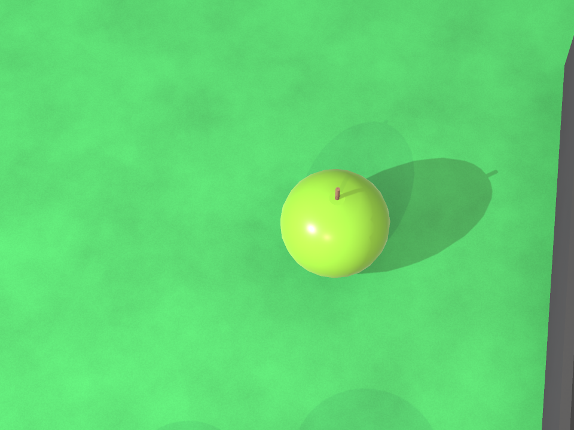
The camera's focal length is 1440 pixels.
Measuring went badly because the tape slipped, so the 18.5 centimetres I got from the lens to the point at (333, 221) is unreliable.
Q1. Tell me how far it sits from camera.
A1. 79.5 centimetres

